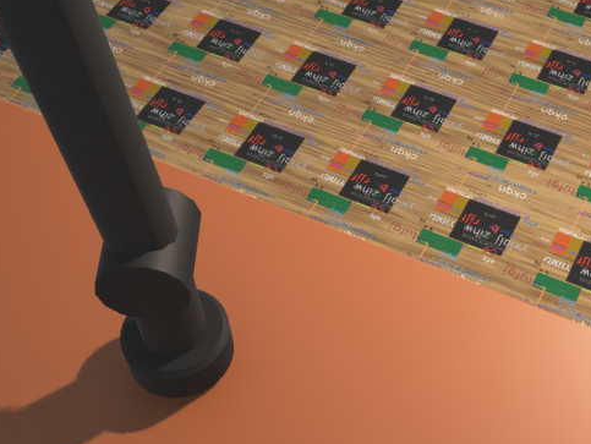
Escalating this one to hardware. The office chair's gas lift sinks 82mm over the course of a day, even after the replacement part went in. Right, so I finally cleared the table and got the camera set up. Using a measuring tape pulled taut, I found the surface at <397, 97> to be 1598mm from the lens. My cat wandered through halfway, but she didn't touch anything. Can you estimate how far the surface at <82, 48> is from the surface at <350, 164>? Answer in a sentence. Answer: It comes to 1119mm.
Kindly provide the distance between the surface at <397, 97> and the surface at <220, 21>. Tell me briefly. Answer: Straight line: 341mm.
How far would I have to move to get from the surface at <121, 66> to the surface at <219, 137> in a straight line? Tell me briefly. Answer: 229mm
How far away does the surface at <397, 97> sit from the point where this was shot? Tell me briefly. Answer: 1598mm from the camera.
